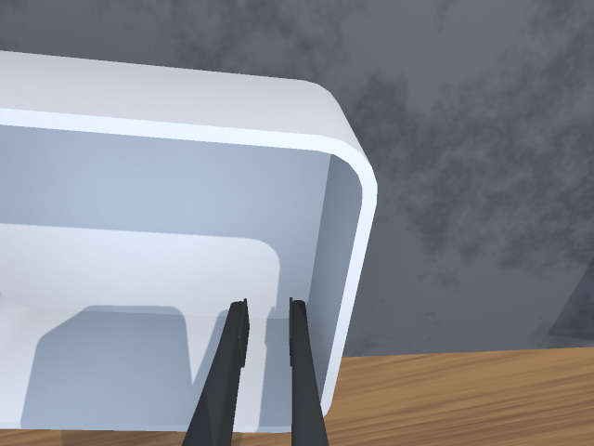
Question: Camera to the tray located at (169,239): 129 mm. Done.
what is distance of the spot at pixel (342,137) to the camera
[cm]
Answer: 7.4

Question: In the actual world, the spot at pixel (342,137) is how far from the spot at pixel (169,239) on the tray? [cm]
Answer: 7.5

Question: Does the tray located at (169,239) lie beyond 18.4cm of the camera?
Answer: no

